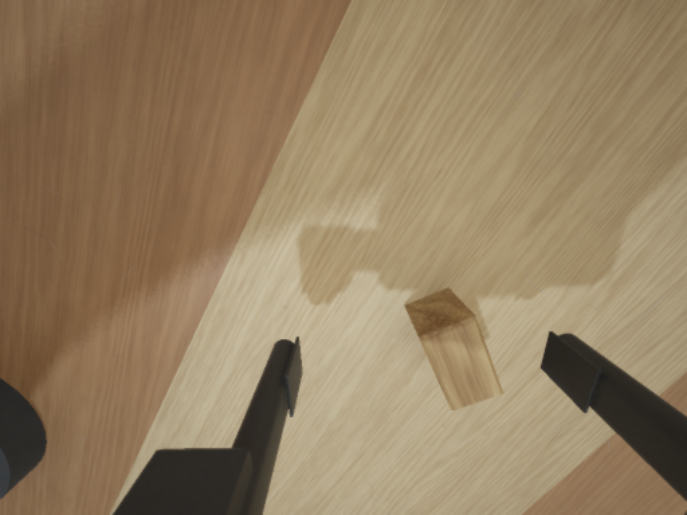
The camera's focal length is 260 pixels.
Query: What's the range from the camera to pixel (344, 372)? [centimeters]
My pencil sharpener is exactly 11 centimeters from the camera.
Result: About 13.7 centimeters.
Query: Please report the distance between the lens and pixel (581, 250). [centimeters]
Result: Around 11.7 centimeters.
